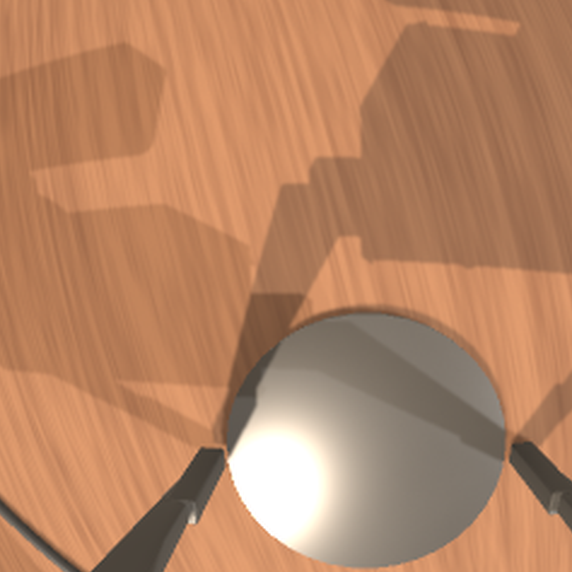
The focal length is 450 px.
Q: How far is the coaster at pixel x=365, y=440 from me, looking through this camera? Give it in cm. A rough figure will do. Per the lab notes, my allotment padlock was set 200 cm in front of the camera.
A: 12 cm
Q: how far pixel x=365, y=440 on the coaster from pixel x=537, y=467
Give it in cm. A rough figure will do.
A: 5 cm
